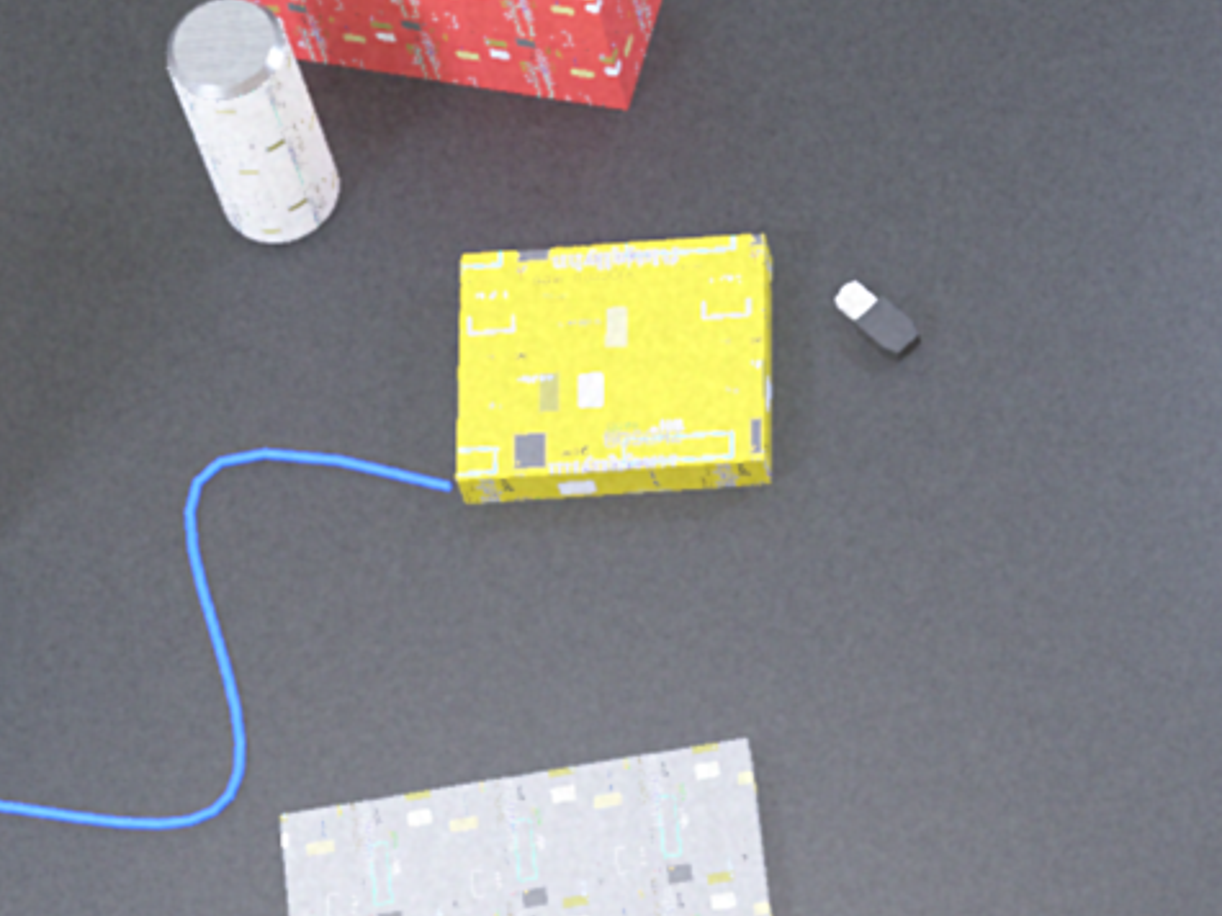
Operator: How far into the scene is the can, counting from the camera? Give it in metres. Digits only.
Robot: 3.51
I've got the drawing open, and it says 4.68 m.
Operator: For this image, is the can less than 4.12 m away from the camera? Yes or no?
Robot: No
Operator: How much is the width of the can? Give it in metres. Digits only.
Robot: 0.07
